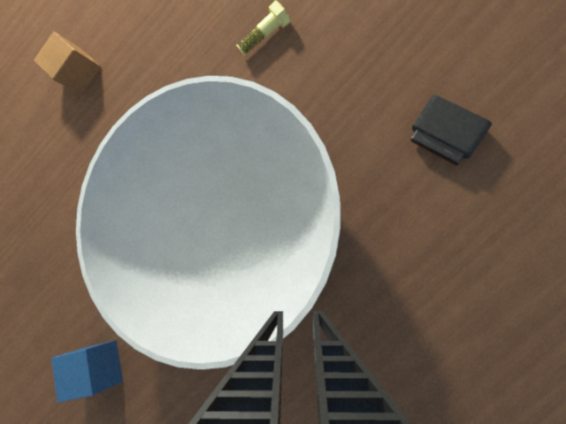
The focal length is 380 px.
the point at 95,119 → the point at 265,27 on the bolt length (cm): 15.5
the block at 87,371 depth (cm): 24.5
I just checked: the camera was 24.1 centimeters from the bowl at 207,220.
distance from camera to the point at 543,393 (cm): 18.3
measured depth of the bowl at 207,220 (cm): 24.1
